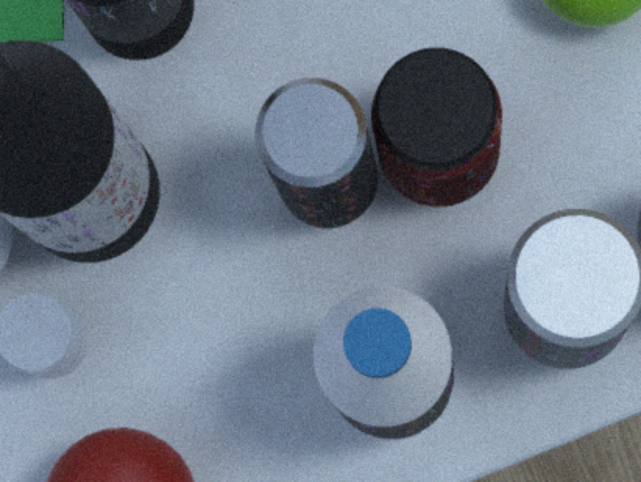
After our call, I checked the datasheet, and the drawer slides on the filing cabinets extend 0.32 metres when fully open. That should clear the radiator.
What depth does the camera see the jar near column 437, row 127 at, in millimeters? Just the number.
1058
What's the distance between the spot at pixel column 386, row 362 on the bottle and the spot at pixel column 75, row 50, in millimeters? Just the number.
319
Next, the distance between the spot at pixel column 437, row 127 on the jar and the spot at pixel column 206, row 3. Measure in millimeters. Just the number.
189
